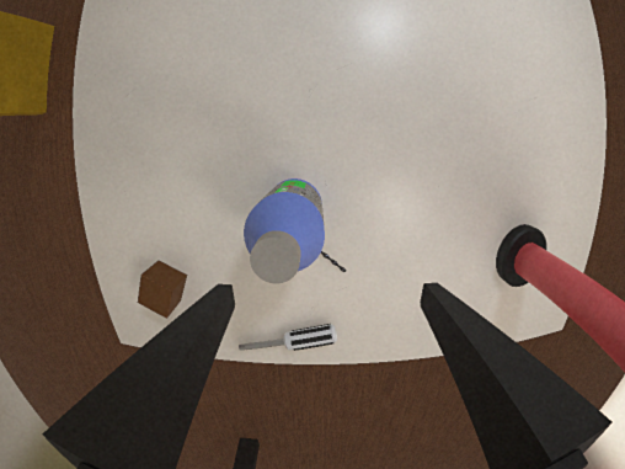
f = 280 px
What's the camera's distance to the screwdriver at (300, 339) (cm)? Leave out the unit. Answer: 33.8
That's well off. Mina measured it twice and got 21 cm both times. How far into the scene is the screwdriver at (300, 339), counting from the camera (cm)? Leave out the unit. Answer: 21
